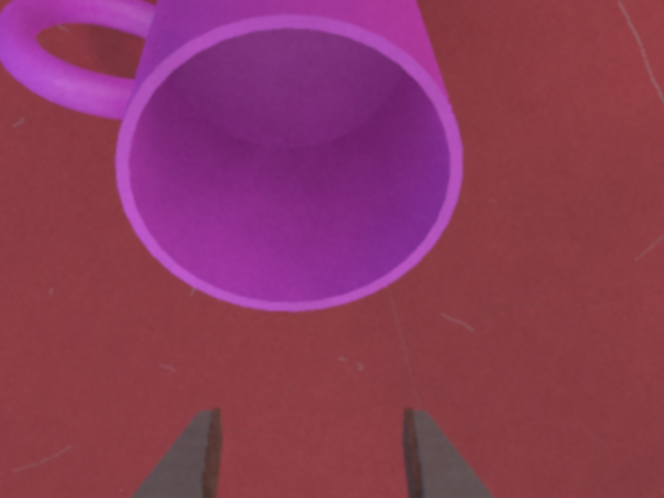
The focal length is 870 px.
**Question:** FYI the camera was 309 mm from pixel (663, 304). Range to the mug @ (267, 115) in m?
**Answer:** Approximately 0.253 metres

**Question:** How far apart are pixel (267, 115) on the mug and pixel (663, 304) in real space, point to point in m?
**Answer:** Approximately 0.158 metres

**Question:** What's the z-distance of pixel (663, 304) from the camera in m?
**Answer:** 0.309 metres

